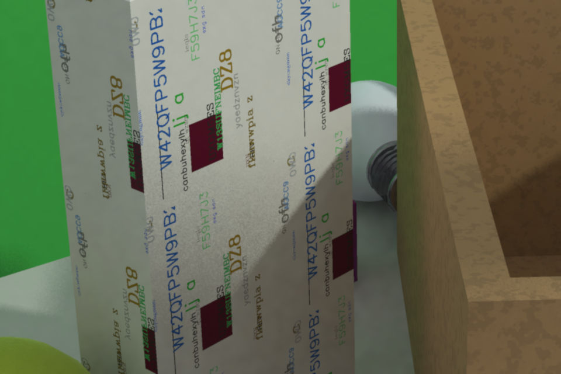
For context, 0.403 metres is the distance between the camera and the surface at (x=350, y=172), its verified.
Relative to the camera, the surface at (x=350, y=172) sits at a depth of 0.403 metres.
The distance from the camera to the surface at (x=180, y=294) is 0.368 metres.
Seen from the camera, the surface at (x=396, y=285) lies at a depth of 0.489 metres.
